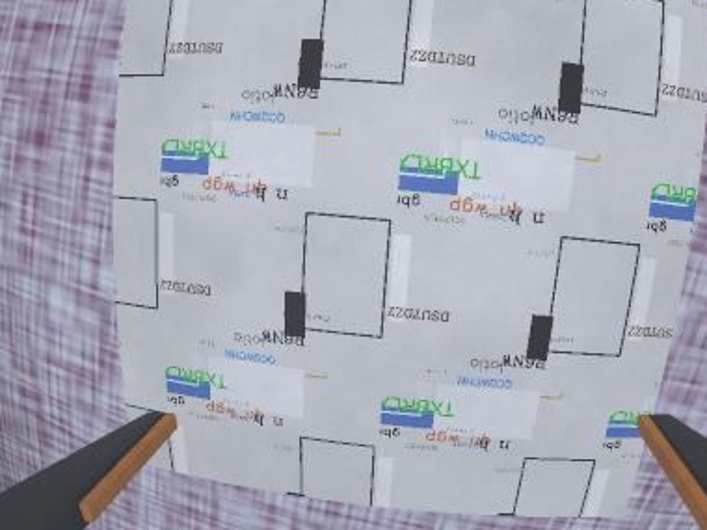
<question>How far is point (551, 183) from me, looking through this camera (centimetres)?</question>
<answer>16.7cm</answer>
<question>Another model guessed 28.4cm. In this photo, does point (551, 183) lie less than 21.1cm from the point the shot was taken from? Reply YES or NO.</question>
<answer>YES</answer>
